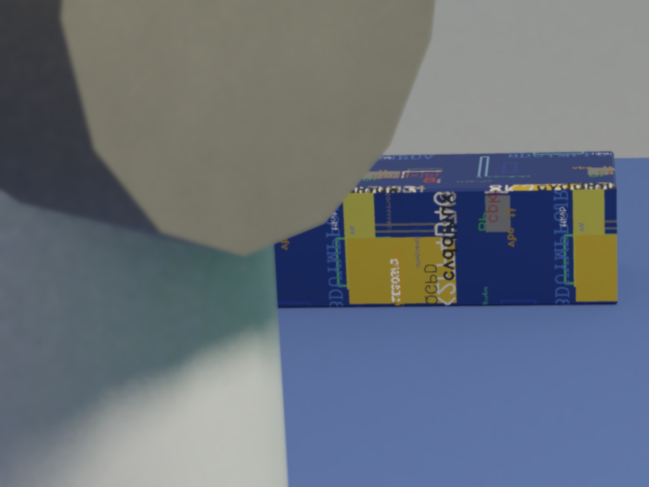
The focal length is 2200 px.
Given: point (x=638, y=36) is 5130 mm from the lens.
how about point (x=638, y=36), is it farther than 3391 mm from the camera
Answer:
yes
